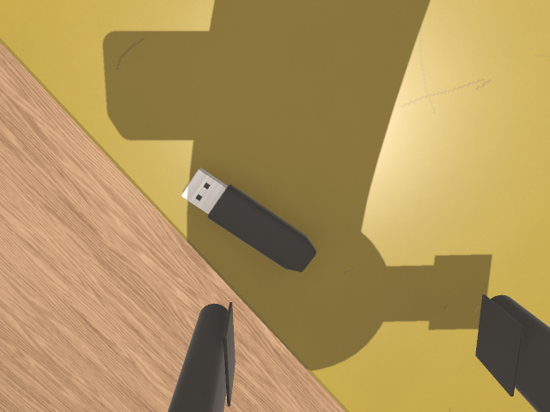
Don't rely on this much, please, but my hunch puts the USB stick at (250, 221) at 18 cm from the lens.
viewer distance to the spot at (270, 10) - 13 cm
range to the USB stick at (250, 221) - 14 cm
